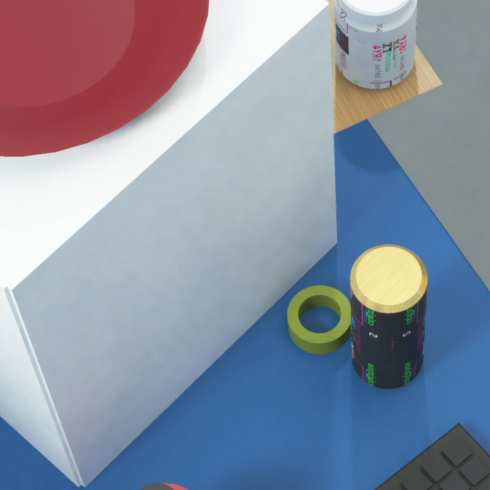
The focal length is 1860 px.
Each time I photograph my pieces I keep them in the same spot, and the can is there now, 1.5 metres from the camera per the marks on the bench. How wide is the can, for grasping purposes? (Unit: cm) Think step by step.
Depth = 150.0 cm, as given
Endpoints: (351, 317), (425, 317)
Size in the image = 425 − 351 = 74 px
Physical size = depth × size in the image / focal length = 150.0 × 74 / 1860 = 6.0 cm
